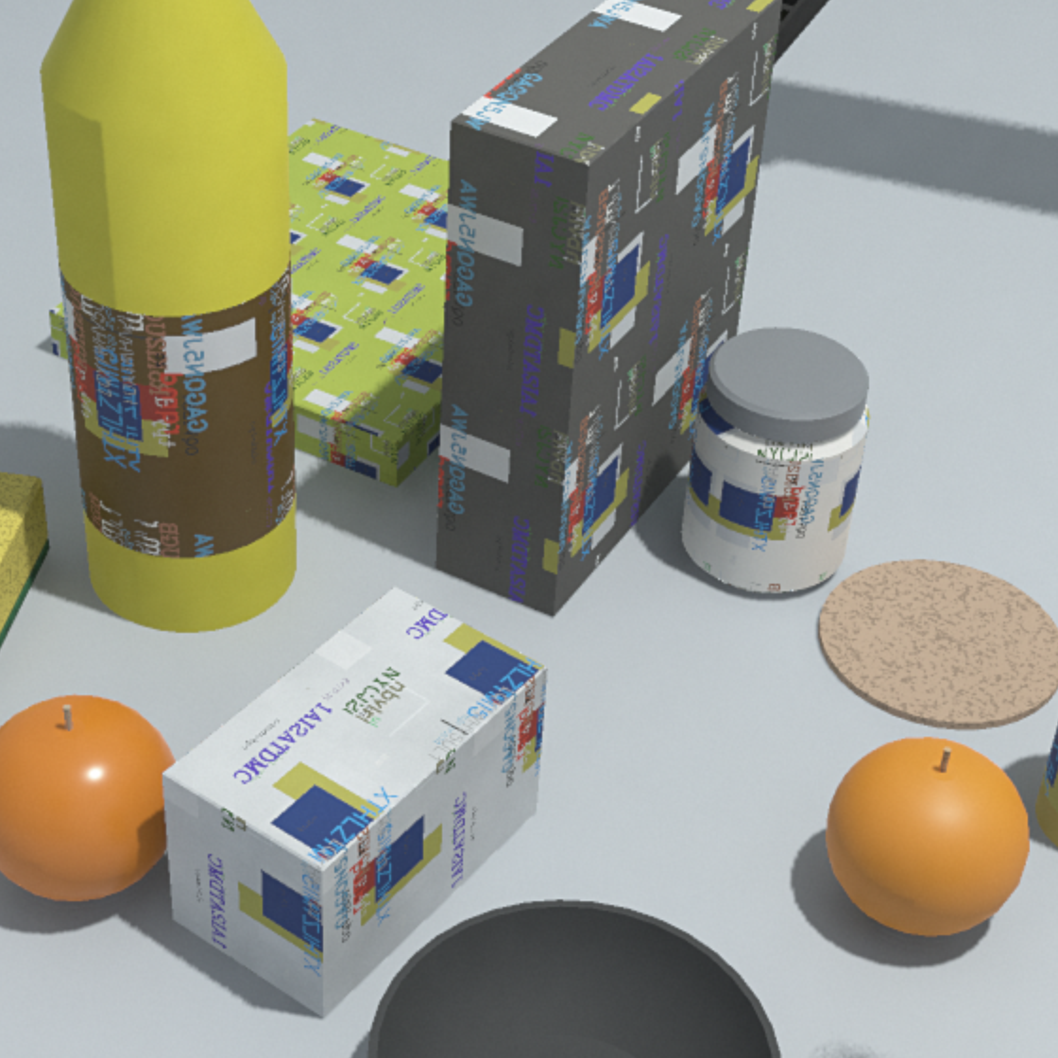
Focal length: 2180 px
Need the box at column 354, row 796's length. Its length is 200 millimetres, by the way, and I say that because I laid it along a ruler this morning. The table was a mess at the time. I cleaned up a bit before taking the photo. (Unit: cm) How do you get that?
Real size = 20.0 cm (given)
No estimate is needed, so the answer is 20.0 cm.
